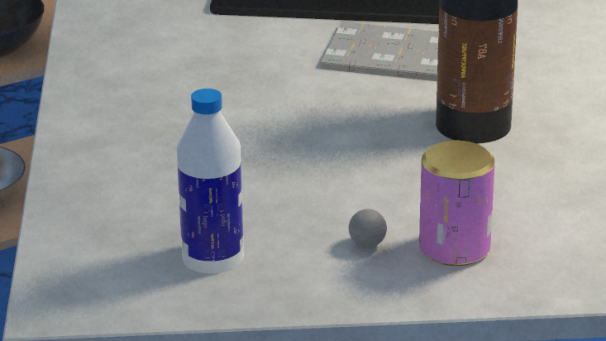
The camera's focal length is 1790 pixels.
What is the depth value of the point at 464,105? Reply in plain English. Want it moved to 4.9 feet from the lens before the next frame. Seen from the camera, the point at 464,105 lies at a depth of 6.6 feet.
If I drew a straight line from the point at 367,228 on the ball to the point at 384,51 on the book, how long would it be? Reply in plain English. Measured in 3D, the distance from the point at 367,228 on the ball to the point at 384,51 on the book is 1.5 feet.
